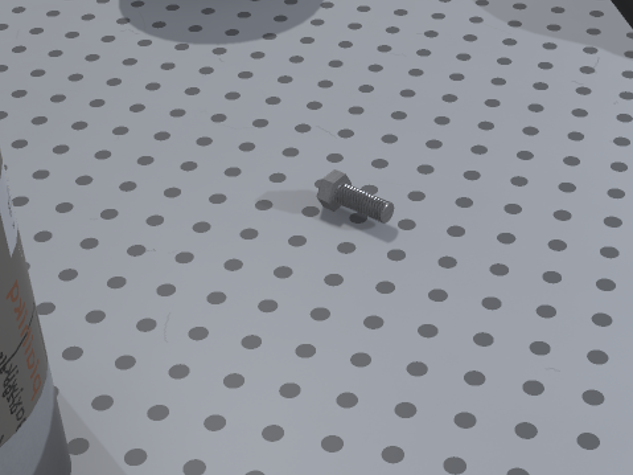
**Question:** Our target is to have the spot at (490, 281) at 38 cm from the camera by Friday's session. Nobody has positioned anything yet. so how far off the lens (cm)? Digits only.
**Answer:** 39

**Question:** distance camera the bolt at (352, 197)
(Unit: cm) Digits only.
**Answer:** 41.5

